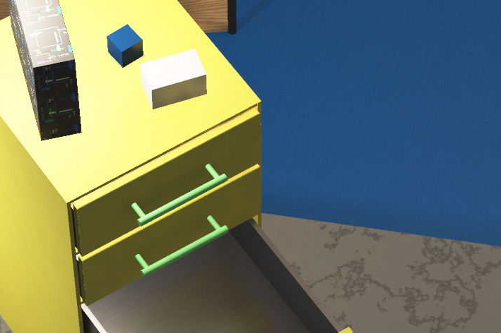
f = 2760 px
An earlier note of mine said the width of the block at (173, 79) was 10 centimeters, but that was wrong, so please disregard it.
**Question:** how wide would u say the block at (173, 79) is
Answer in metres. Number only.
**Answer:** 0.09

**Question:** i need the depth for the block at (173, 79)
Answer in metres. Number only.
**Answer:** 3.77

